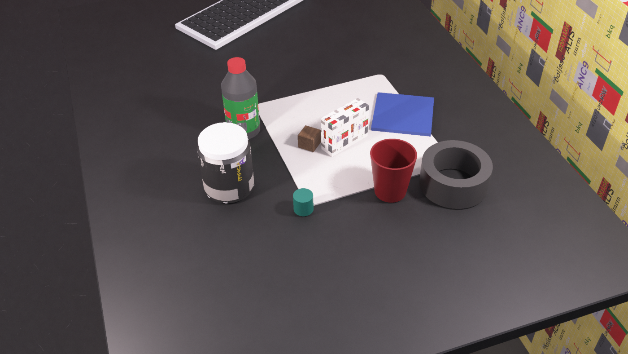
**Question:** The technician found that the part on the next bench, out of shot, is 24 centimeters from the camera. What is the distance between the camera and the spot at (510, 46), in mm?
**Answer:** About 1595 mm

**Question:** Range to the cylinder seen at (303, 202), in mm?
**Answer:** About 1066 mm

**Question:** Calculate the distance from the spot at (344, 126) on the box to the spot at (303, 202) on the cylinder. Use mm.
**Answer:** About 173 mm

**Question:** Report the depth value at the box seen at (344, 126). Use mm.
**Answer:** About 1164 mm

